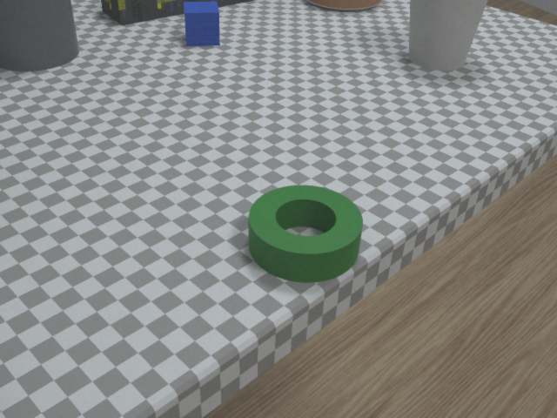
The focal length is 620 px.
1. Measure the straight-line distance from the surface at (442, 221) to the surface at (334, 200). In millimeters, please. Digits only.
80
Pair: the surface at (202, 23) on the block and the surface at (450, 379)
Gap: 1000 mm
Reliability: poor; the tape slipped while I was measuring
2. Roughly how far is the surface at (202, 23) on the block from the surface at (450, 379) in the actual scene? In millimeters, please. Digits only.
1023
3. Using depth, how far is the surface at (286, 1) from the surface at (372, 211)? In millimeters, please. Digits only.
380
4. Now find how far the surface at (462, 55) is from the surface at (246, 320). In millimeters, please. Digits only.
344
